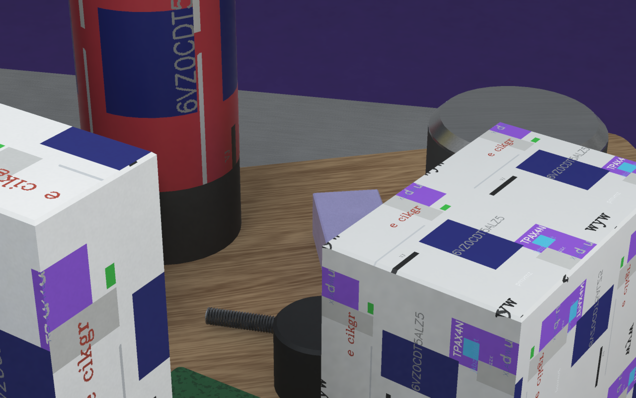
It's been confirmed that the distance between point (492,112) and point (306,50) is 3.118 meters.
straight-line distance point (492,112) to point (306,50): 3.118 meters
